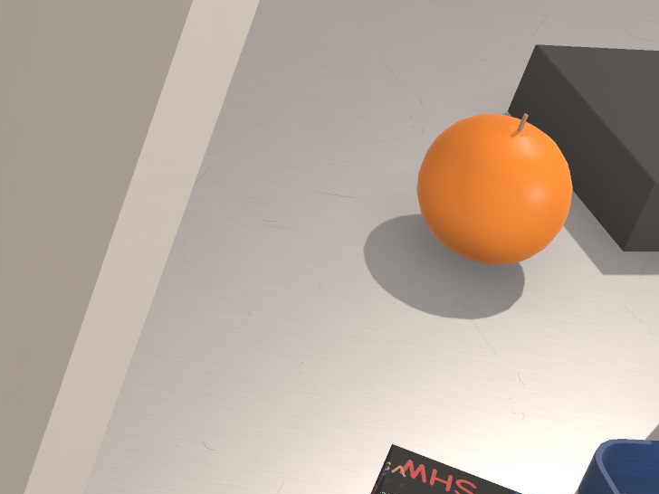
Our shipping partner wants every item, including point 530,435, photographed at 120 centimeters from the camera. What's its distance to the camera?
Point 530,435 has a depth from the camera of 135.8 centimeters.
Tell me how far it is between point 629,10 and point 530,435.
From point 629,10 to point 530,435 it is 53.4 centimeters.
